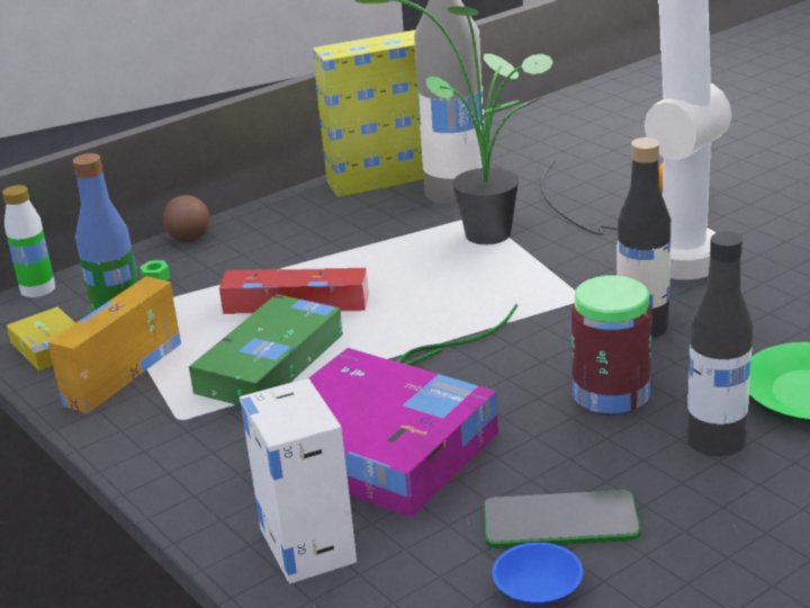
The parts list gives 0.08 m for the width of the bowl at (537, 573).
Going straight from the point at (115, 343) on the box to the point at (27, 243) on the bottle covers 0.28 m.
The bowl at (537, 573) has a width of 0.08 m.
